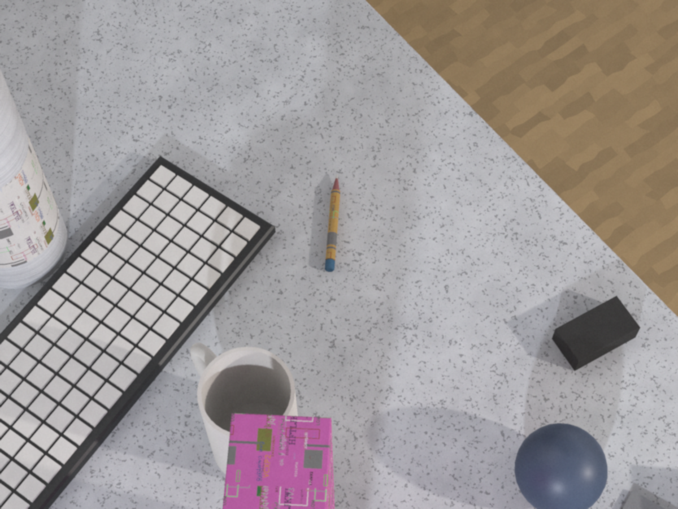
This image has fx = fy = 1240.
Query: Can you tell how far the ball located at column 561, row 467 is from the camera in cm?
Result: 92.7cm.
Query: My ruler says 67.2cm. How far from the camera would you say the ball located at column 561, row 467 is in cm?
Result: 67.2cm.
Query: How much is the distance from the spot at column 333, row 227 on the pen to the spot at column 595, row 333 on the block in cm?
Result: 17.8cm.
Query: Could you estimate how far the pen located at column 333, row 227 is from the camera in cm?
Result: 79.4cm.
